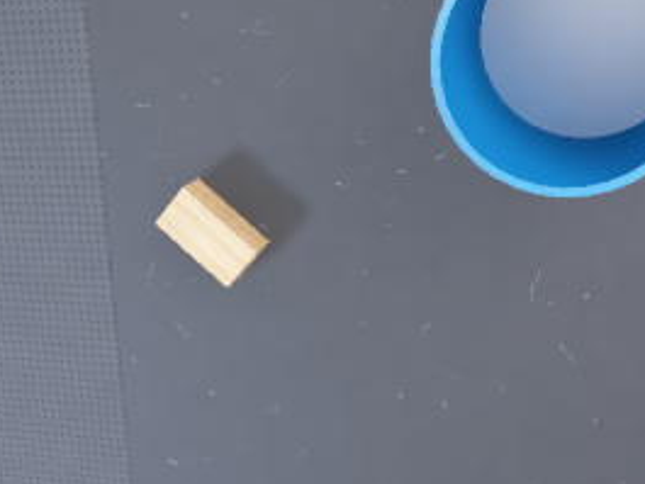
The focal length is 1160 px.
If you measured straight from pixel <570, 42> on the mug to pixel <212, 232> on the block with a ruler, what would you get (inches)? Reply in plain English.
Looks like 6.6 inches.

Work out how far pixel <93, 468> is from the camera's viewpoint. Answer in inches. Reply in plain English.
Close to 66.8 inches.

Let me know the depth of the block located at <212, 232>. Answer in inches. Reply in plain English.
The block located at <212, 232> sits about 20.2 inches away.

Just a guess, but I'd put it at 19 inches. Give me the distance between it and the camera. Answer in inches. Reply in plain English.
Roughly 20.2 inches from the viewpoint.

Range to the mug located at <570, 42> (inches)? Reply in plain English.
About 18.5 inches.

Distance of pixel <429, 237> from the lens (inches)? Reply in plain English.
Close to 20 inches.

